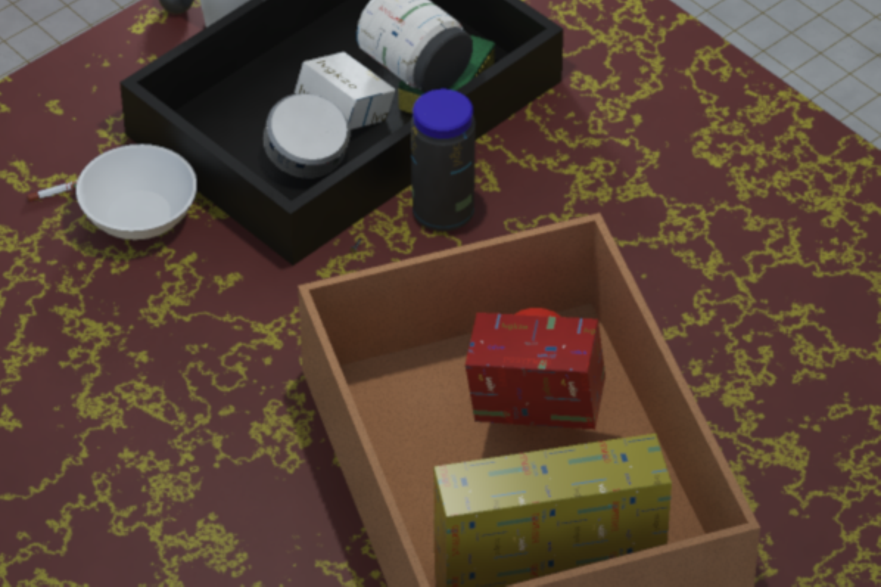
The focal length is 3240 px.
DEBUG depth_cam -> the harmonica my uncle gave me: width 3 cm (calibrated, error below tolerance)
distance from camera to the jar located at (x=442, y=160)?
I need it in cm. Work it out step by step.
Real size ≈ 6.1 cm
Edge pixels: (411, 160), (473, 160)
Size in the image = 473 - 411 = 62 px
Depth = focal length × real size / size in the image = 3240 × 6.1 / 62 = 318.8 cm
